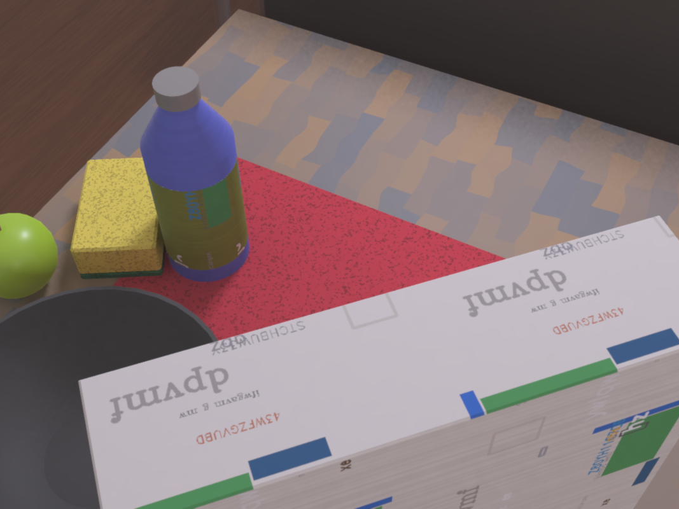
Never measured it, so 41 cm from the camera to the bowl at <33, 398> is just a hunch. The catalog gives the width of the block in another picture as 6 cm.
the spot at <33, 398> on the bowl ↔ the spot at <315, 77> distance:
40.4 cm
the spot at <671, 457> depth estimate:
56.9 cm
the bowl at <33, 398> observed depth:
58.3 cm
